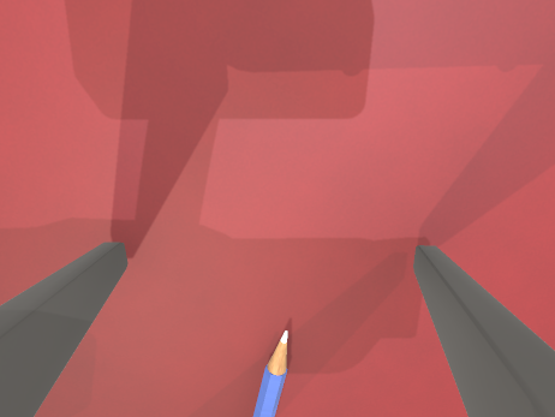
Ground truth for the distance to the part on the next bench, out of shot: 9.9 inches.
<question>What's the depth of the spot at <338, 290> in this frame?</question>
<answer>5 inches</answer>
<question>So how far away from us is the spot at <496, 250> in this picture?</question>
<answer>4.7 inches</answer>
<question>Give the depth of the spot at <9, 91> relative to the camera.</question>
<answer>4.1 inches</answer>
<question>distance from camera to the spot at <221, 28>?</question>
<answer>3.8 inches</answer>
